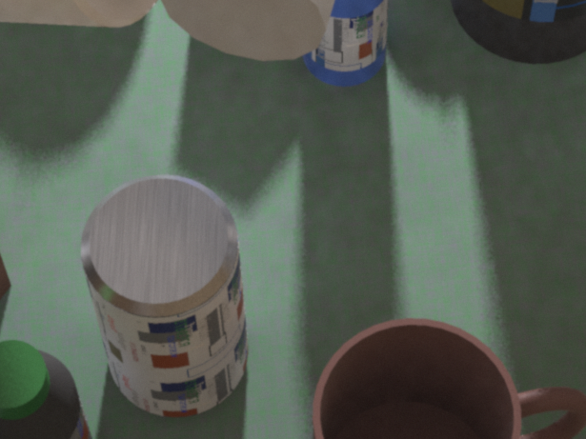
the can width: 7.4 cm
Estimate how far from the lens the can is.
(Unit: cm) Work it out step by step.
Real size ≈ 7.4 cm (from the question)
Opposite edges: (92, 303), (242, 289)
Size in pixels = √((242 - 92)² + (303 - 289)²) = 151 px
Focal length ≈ 1810 px
Depth = focal length · real size / size in pixels = 1810 · 7.4 / 151 = 88.7 cm
